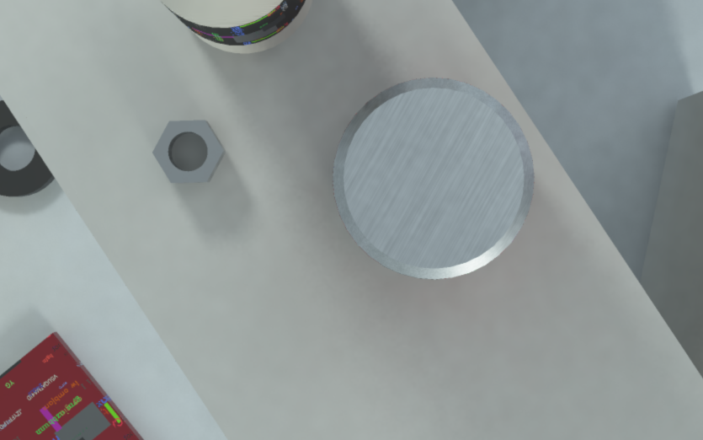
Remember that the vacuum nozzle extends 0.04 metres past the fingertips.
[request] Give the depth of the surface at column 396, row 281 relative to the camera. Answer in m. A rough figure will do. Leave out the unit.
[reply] 0.84
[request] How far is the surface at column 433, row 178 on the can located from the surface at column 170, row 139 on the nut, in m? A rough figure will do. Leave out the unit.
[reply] 0.14
